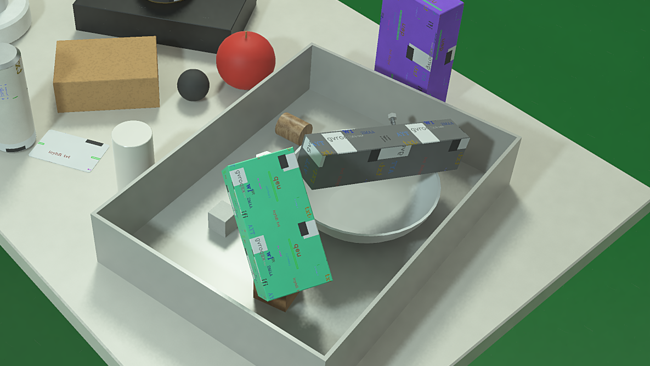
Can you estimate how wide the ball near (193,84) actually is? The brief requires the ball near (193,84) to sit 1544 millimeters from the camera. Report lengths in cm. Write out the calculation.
Distance ≈ 122.1 cm
Edges: (177, 85), (209, 85)
Size in pixels = 209 − 177 = 32 px
Focal length ≈ 940 px
Actual size = distance × size in pixels / focal length = 122.1 × 32 / 940 = 4.2 cm
